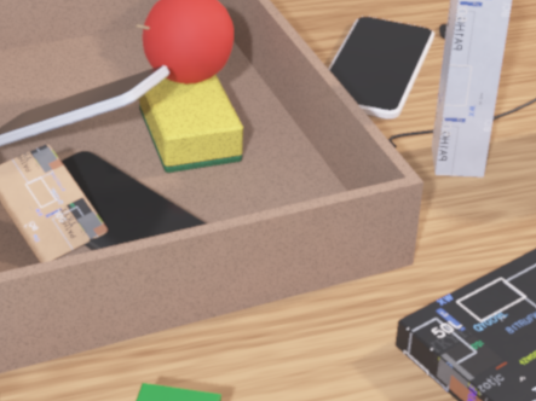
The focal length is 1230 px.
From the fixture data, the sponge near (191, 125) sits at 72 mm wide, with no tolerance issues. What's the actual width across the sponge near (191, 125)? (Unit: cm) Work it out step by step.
Physical span = 7.2 cm (from the question)
So the width is 7.2 cm.
